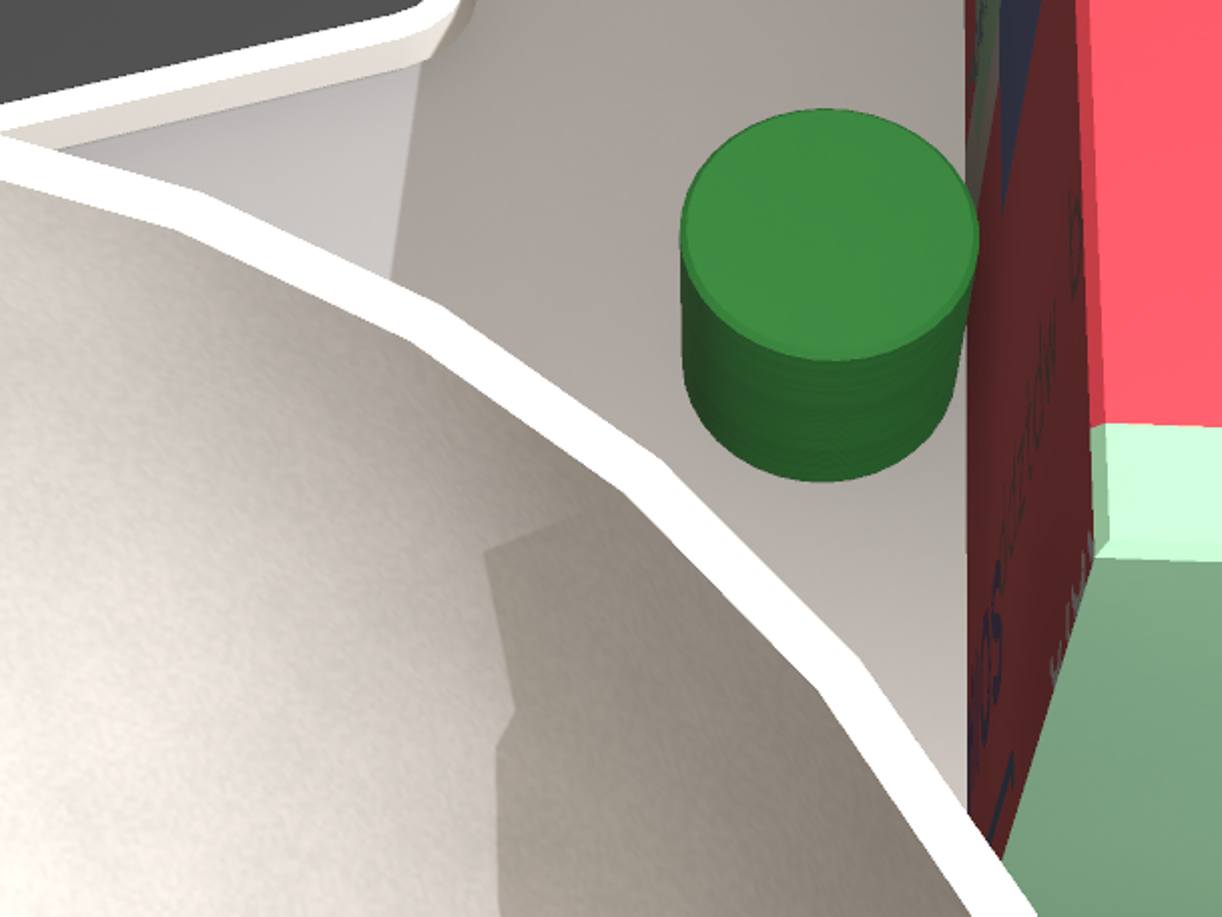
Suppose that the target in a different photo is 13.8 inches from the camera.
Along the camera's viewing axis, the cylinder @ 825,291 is 8.6 inches out.
